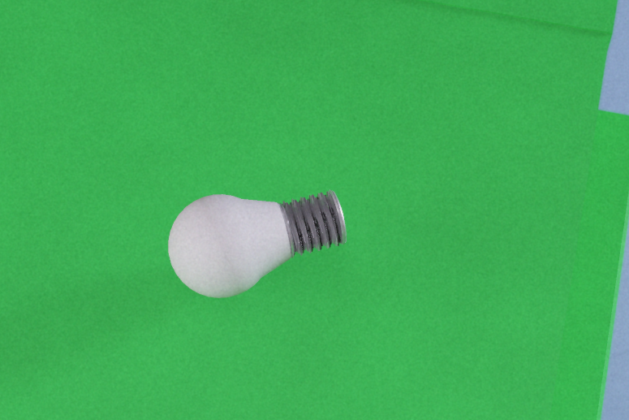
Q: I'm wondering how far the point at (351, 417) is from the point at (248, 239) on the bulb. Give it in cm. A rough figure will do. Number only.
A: 4
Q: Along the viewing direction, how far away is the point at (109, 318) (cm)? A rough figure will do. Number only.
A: 31
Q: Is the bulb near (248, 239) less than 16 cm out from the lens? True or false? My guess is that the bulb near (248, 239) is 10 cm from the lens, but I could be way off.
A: False
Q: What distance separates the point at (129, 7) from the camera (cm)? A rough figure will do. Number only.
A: 35
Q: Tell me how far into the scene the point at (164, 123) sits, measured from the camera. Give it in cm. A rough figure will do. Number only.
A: 34
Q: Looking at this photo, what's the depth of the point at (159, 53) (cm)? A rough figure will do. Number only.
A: 35
